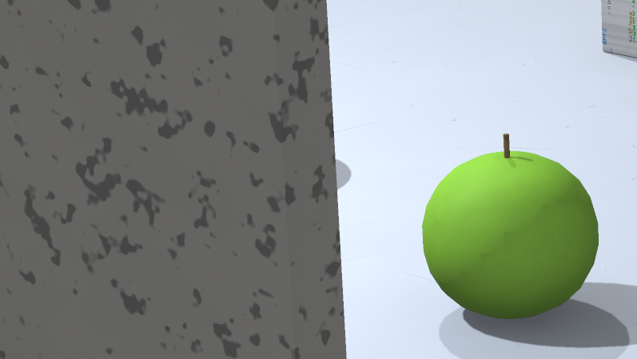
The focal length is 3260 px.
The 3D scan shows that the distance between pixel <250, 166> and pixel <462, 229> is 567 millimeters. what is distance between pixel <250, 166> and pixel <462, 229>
567 millimeters
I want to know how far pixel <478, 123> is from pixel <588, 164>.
94 millimeters
